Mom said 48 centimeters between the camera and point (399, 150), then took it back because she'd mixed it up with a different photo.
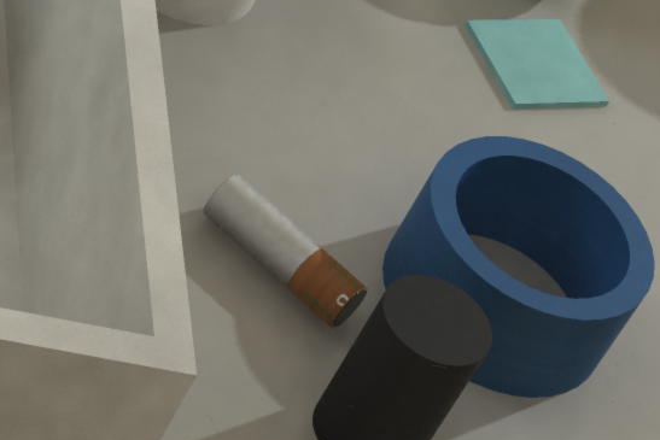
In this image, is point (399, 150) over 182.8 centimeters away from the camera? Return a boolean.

False

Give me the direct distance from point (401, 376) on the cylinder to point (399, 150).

19.6 centimeters

